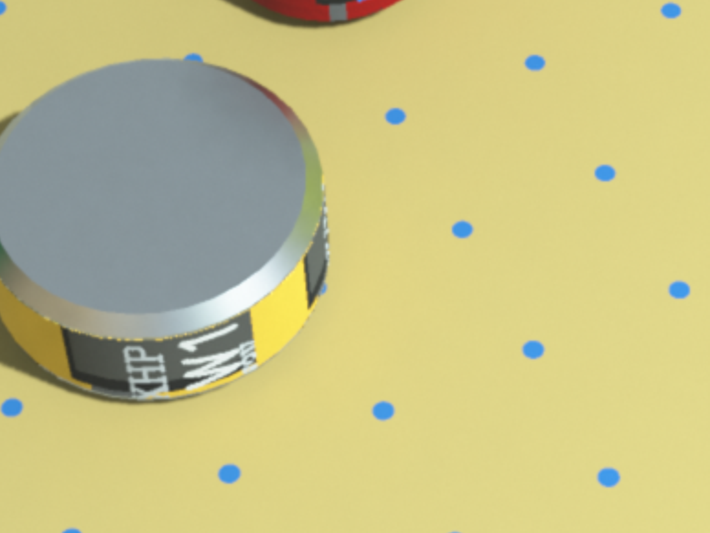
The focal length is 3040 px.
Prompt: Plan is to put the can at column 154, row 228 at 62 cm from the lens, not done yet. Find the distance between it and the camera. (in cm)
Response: 73.1 cm.

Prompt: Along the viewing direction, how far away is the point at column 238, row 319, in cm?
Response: 72.3 cm.

